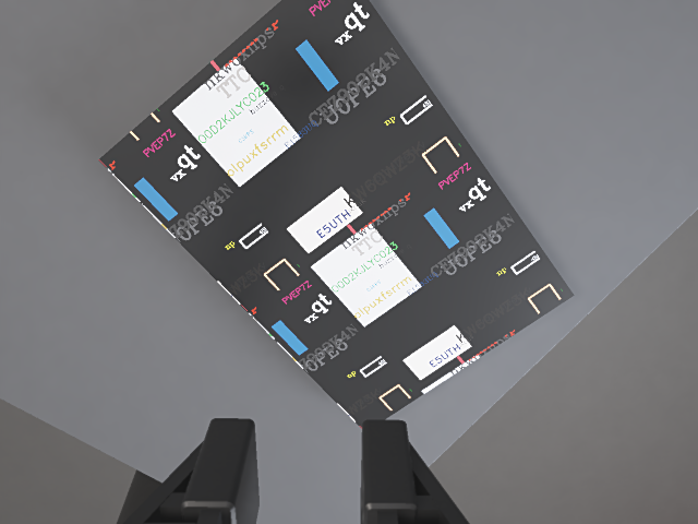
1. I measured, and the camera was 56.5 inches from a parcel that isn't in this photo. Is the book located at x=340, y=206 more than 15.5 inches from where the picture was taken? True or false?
false
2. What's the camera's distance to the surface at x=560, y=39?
12.9 inches
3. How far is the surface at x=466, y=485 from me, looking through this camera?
66.3 inches
